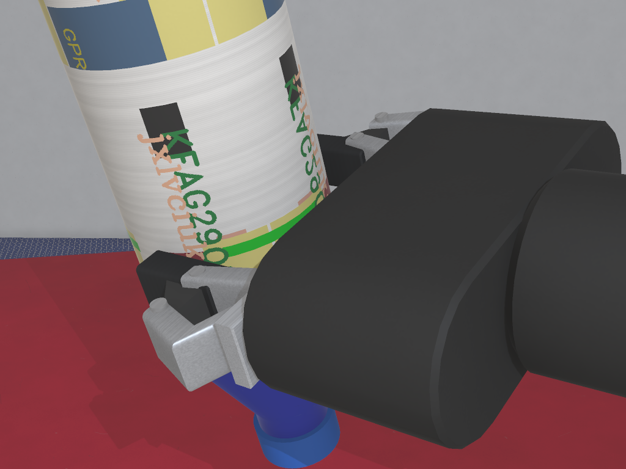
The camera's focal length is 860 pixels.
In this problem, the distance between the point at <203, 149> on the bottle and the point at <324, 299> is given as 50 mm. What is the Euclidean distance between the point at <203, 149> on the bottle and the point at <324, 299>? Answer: 50 mm.
